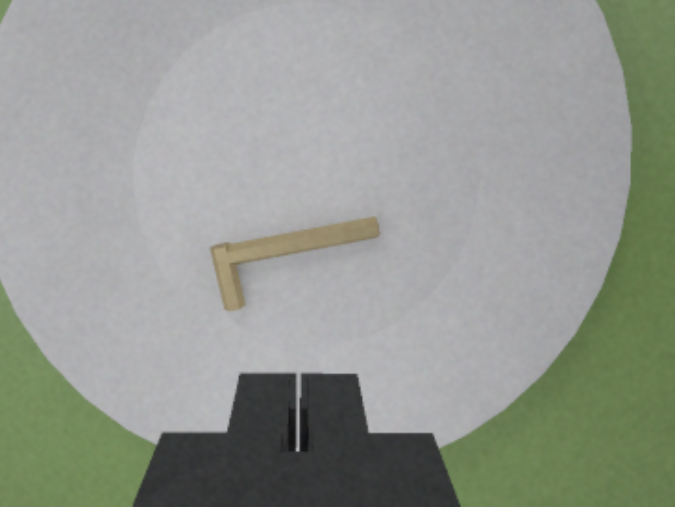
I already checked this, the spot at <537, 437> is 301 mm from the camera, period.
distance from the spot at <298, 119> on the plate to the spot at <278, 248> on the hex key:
56 mm
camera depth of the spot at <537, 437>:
301 mm
